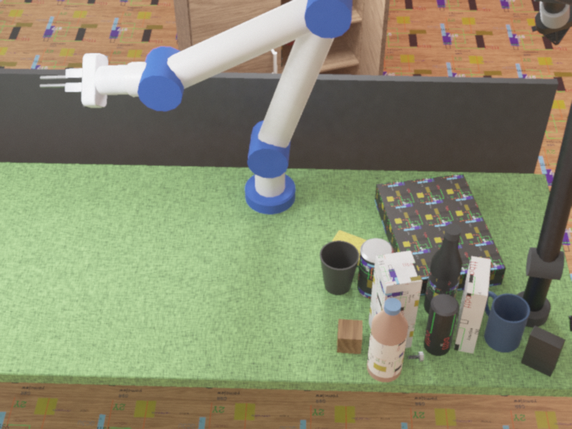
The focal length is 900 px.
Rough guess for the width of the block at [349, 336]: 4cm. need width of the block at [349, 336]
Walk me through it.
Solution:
Depth ≈ 173.6 cm
Edges: (337, 335), (361, 337)
Apparent size = √((361 − 337)² + (337 − 335)²) = 24 px
Actual size = depth × apparent size / focal length = 173.6 × 24 / 900 = 4.6 cm
